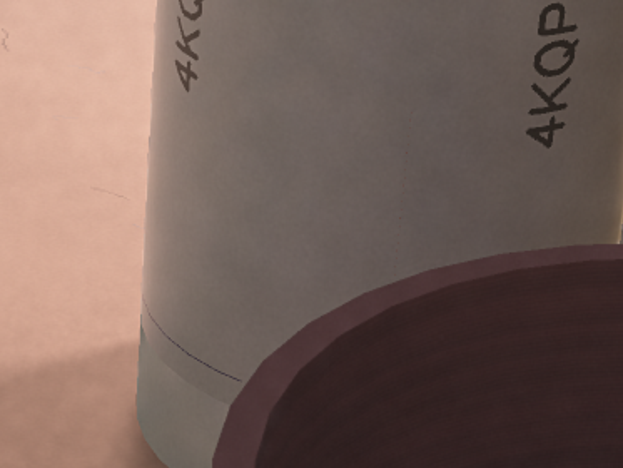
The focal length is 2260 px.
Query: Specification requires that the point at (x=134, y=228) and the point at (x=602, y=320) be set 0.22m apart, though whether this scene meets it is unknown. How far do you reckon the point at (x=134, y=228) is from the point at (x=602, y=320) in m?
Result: 0.186m
